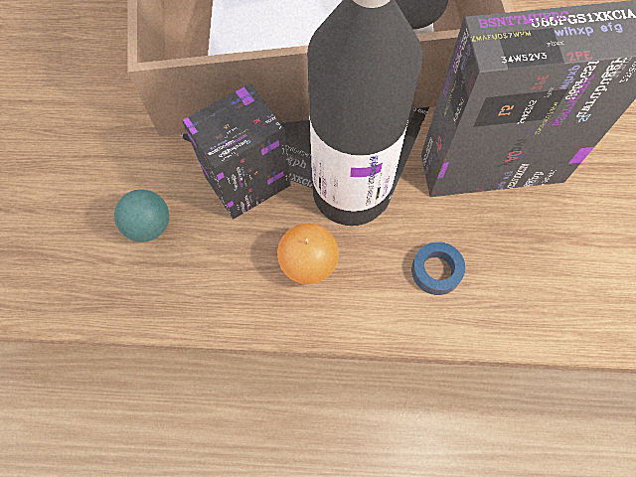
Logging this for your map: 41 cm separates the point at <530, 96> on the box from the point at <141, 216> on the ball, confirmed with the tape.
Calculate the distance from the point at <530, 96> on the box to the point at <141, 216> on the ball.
41 cm
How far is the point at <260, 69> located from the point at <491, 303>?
36.5 cm
